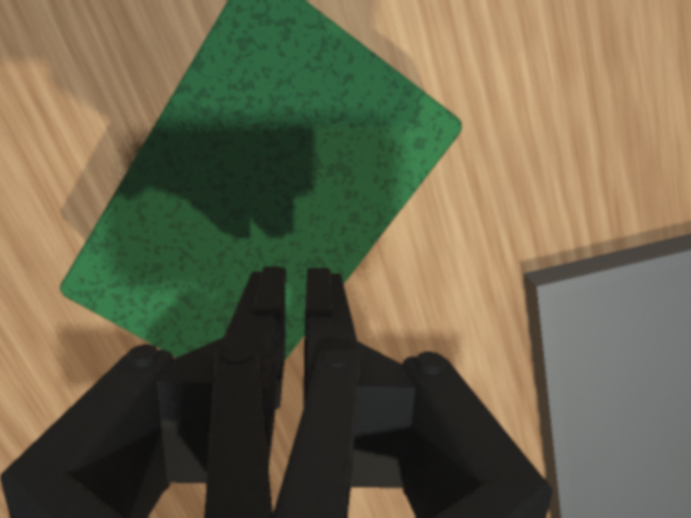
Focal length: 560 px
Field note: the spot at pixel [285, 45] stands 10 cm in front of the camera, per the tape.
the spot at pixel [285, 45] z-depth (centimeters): 10
